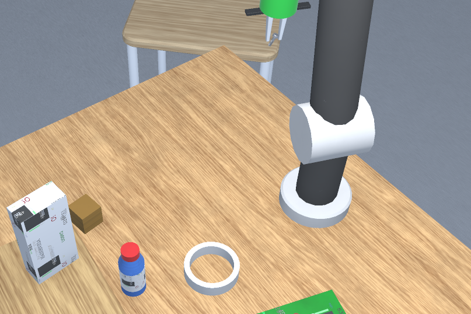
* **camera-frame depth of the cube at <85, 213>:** 1.196 metres
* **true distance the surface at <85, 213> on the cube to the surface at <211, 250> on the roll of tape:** 0.231 metres
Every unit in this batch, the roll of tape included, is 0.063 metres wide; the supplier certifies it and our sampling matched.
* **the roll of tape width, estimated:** 0.063 metres
